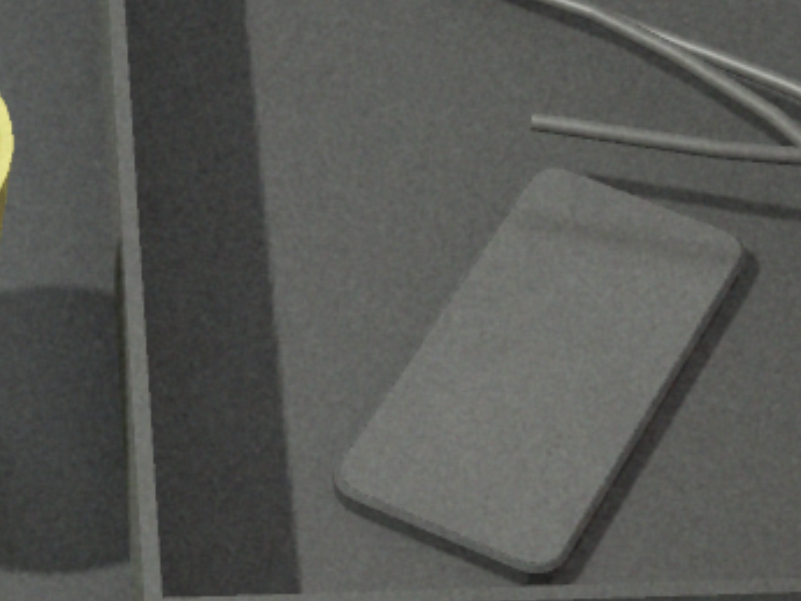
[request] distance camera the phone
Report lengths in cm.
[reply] 94.9
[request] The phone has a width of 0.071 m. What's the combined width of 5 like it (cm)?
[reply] 35.5
